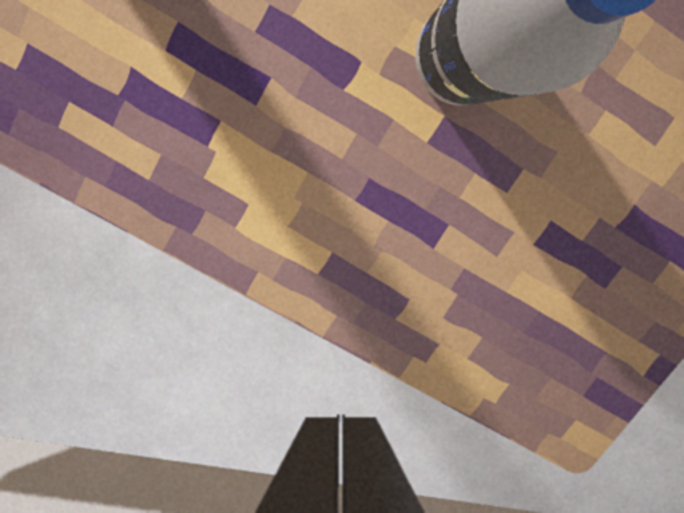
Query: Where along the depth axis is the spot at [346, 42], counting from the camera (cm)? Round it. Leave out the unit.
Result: 33
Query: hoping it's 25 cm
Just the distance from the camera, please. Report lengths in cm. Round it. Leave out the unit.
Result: 33
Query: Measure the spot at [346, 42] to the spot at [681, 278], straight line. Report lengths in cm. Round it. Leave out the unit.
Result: 32
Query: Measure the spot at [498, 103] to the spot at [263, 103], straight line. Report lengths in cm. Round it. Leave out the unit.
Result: 17
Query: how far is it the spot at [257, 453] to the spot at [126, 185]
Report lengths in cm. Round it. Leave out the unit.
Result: 25
